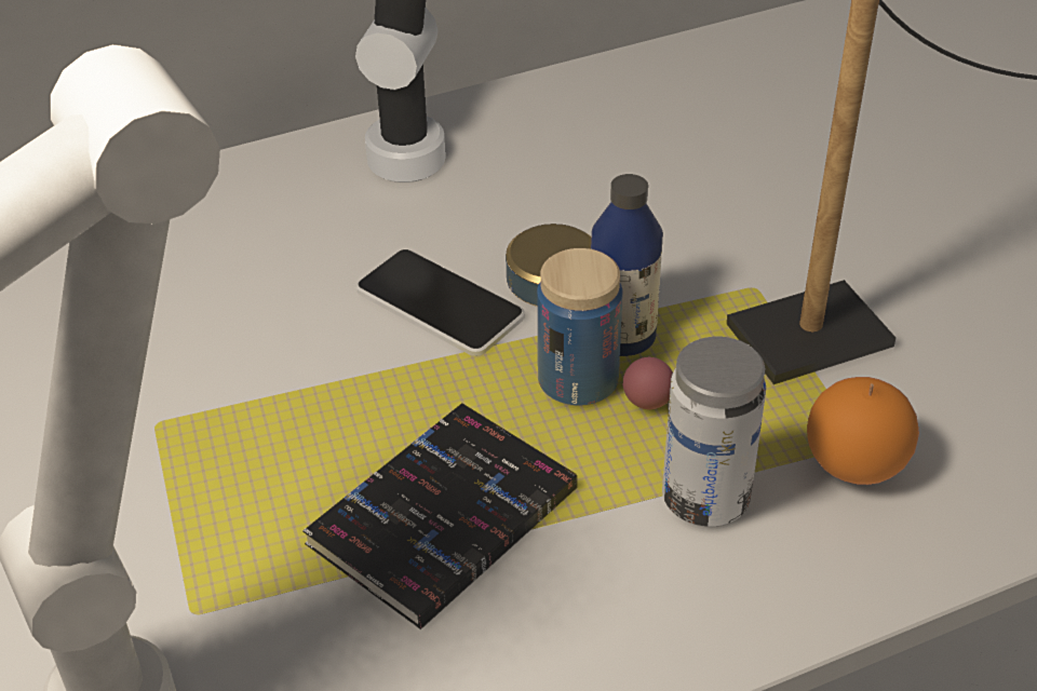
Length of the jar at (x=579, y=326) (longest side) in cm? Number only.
13
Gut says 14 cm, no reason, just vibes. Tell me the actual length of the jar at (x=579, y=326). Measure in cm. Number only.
13
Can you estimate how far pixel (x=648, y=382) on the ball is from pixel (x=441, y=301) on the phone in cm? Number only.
22
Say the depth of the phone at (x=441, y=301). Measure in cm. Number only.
129
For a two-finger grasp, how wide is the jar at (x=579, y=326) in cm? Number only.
6
